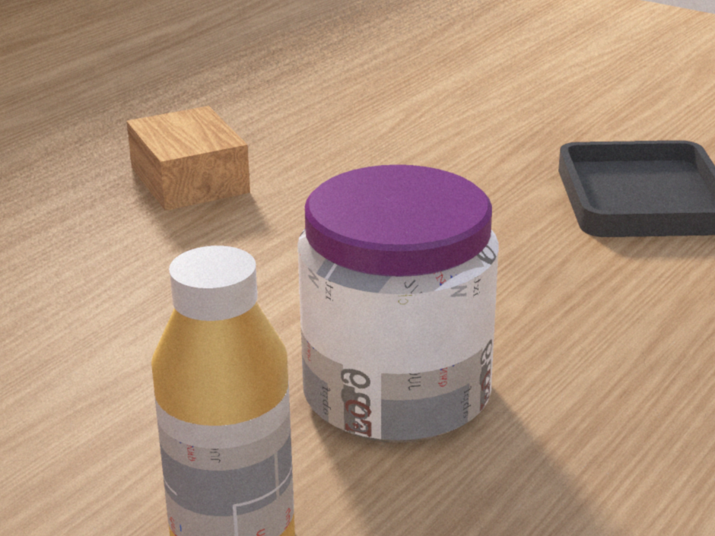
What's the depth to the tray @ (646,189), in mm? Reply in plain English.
The distance from the camera to the tray @ (646,189) is 764 millimetres.
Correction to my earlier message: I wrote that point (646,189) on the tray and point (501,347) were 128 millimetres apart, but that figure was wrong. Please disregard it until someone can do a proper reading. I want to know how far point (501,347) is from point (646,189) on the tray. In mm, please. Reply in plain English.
The distance from point (646,189) on the tray to point (501,347) is 199 millimetres.
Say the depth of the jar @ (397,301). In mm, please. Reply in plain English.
The jar @ (397,301) is at a depth of 511 millimetres.
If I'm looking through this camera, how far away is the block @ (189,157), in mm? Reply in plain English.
Along the camera's viewing axis, the block @ (189,157) is 743 millimetres out.
